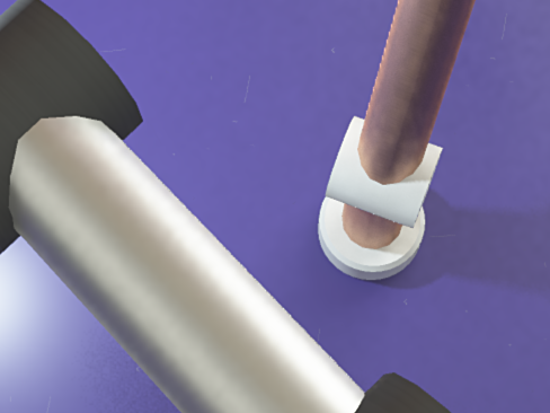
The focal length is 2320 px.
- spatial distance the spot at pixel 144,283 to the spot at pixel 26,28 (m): 0.18
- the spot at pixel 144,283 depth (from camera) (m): 1.32
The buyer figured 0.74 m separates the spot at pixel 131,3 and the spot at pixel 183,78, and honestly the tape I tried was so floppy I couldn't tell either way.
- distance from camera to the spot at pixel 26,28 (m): 1.39
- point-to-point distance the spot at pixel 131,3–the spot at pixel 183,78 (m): 0.08
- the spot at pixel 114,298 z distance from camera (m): 1.33
